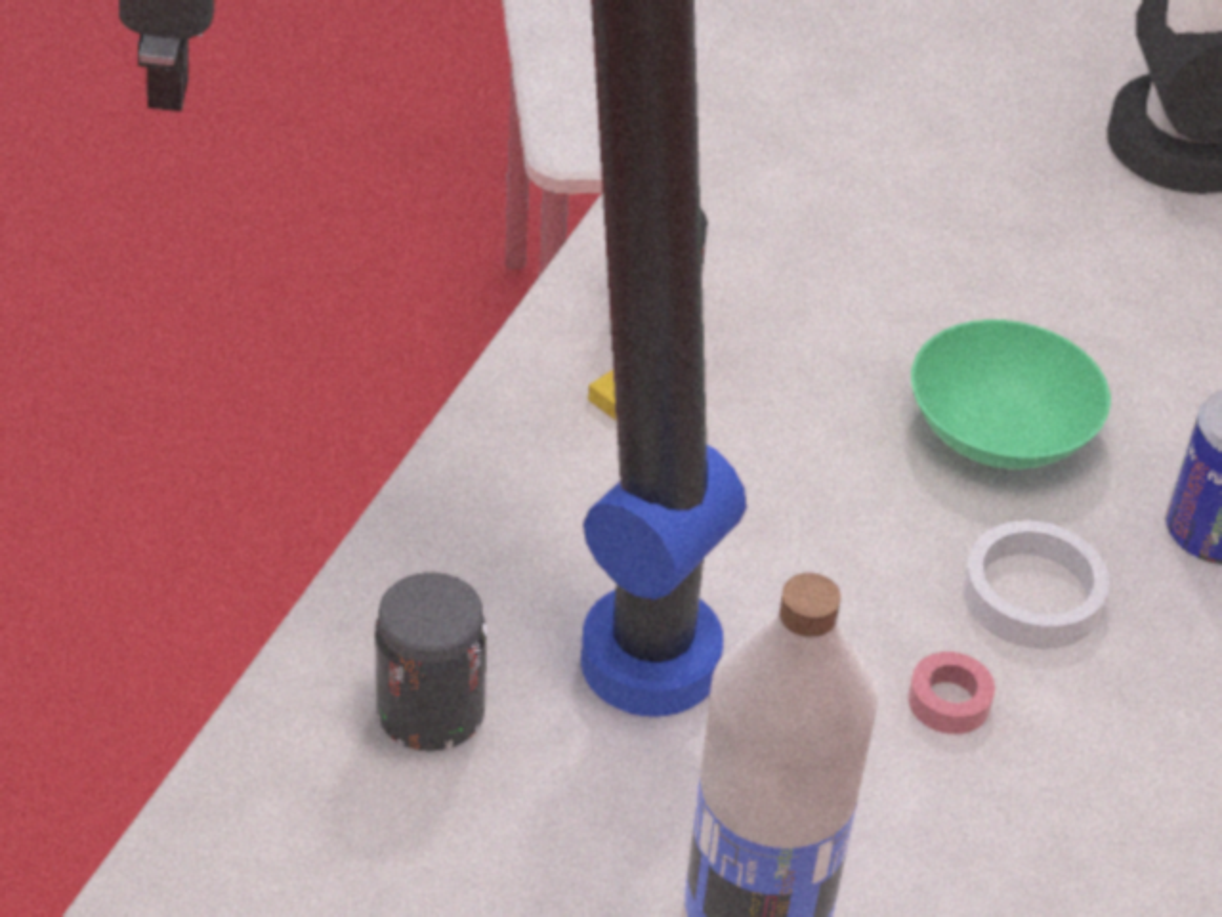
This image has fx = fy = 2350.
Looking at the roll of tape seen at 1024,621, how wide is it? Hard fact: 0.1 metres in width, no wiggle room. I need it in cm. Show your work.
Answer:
Real size: about 10.0 cm, as given
Answer: 10.0 cm
